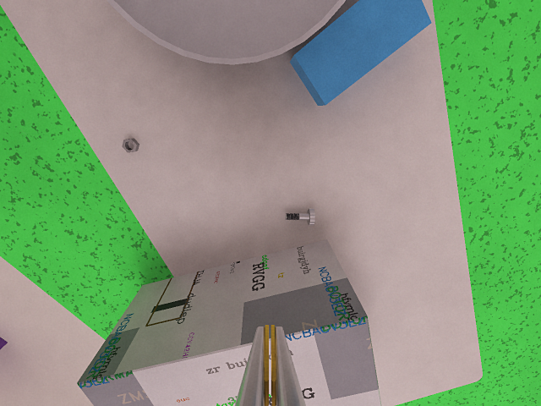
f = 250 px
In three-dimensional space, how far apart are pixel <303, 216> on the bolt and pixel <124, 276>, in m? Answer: Roughly 0.173m.
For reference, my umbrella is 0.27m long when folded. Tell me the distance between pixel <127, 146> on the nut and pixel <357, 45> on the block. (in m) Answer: Approximately 0.174m.
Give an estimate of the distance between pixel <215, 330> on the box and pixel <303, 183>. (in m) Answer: About 0.125m apart.
